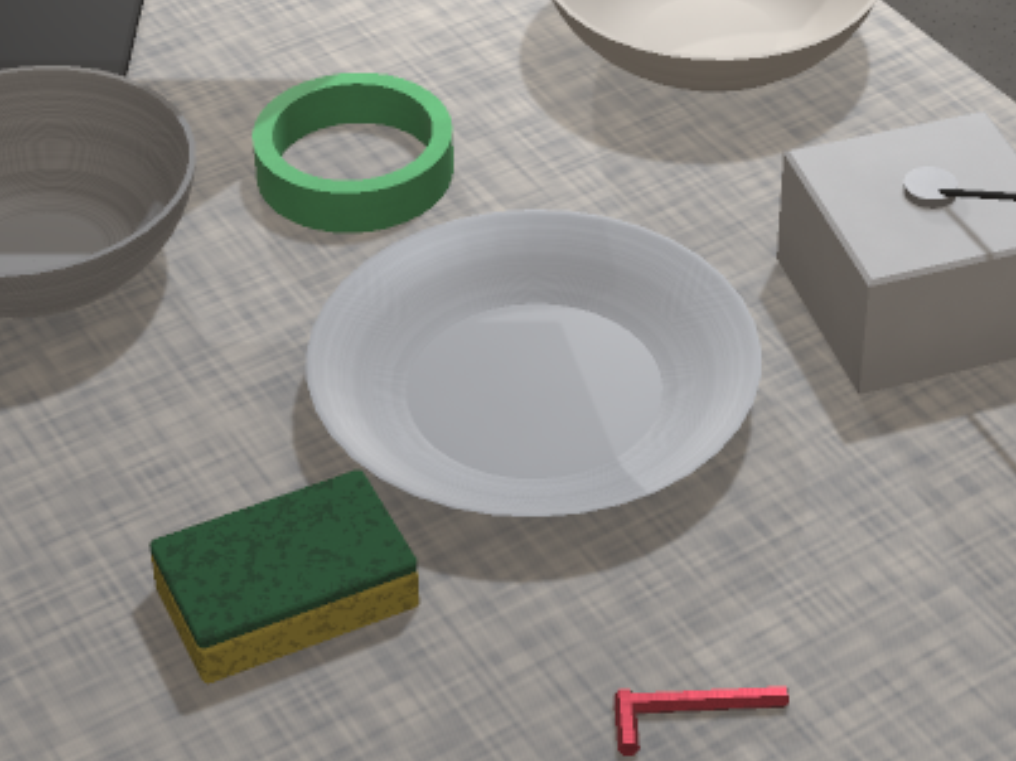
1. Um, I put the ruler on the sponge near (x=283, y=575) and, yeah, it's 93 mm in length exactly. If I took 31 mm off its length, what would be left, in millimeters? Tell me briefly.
That would be 62 mm.
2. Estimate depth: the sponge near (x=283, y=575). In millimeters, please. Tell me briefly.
The camera is separated from the sponge near (x=283, y=575) by 990 mm.
